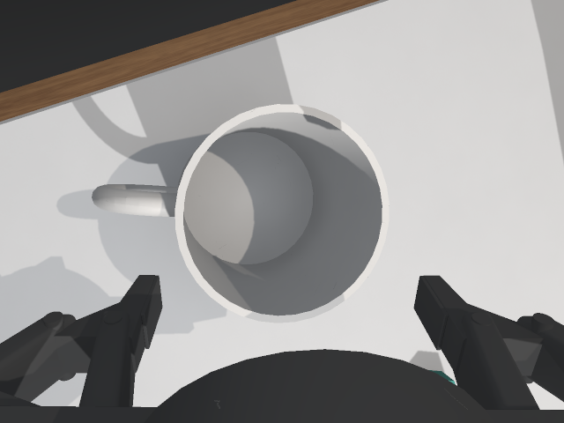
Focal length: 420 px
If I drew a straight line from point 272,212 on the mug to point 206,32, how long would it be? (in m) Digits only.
1.011
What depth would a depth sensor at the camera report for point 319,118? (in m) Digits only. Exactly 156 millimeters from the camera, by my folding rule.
0.156
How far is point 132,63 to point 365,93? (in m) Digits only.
0.95
